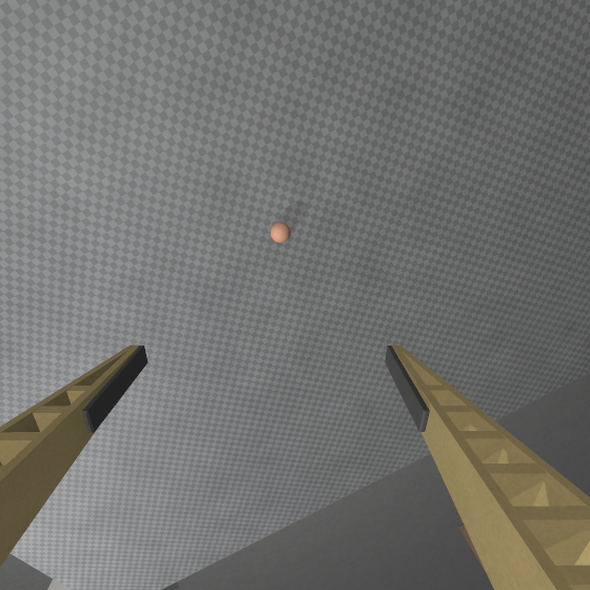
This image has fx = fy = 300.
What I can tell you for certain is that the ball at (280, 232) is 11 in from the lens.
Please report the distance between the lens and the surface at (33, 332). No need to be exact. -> 12 in
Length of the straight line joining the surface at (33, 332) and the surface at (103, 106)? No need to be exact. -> 9 in
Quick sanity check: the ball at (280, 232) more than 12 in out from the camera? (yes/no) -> no
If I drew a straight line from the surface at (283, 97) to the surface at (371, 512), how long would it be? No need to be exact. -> 68 in
